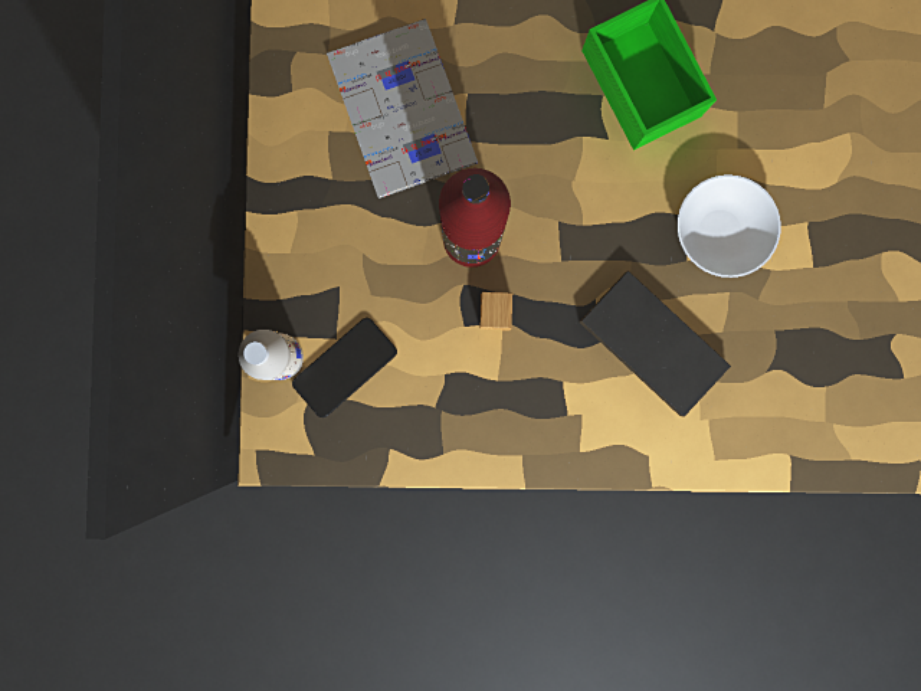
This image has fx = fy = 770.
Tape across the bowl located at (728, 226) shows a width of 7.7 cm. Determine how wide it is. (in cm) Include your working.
True size ≈ 7.7 cm (given)
No estimate is needed, so the answer is 7.7 cm.
